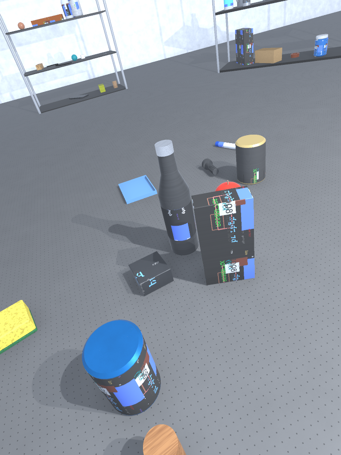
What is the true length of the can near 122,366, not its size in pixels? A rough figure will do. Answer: Roughly 5 inches.
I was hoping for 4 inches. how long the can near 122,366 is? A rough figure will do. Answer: Roughly 5 inches.
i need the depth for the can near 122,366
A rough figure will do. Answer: That's 12 inches.
